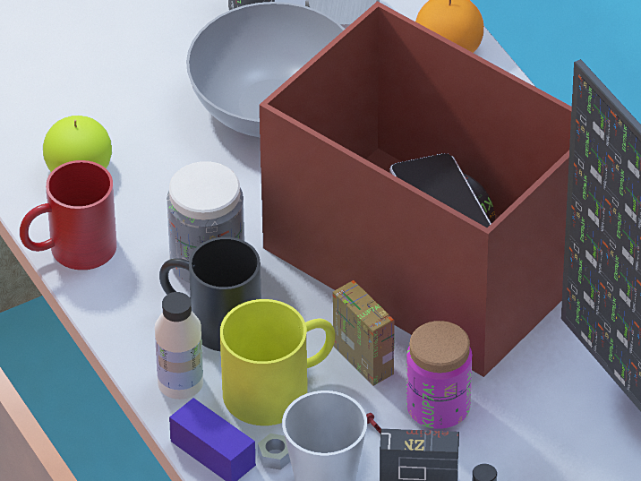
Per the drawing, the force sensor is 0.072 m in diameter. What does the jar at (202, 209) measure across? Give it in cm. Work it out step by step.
Depth ~ 429.5 cm
Edges: (168, 212), (243, 208)
Size in the image = sqrt((243 - 168)**2 + (212 - 208)**2) = 75 px
Focal length ~ 4060 px
Actual size = depth * size in the image / focal length = 429.5 * 75 / 4060 = 7.9 cm
